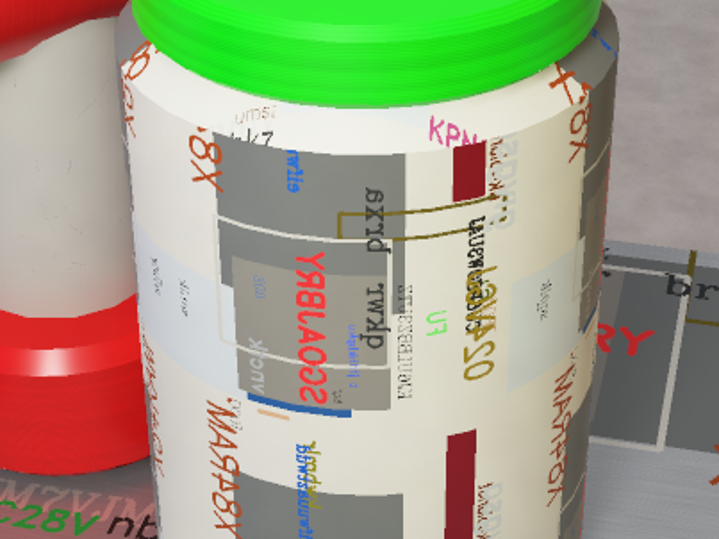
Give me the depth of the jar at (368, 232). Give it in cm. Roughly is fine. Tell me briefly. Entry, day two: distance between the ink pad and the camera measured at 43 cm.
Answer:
I'd say 30 cm.
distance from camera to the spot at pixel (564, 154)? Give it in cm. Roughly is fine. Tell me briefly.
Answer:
Its depth is about 31 cm.
